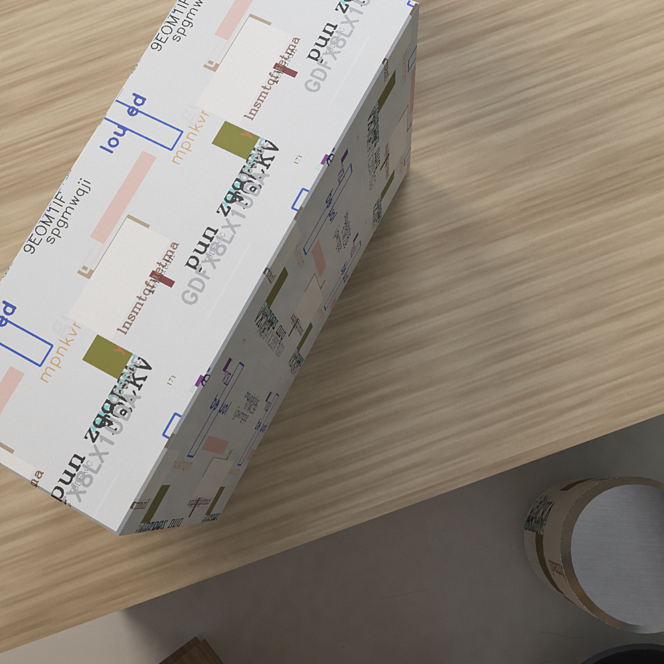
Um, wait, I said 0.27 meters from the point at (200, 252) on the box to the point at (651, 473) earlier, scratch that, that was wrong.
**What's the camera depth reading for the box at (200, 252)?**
0.182 meters

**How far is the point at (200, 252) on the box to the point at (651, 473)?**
0.384 meters

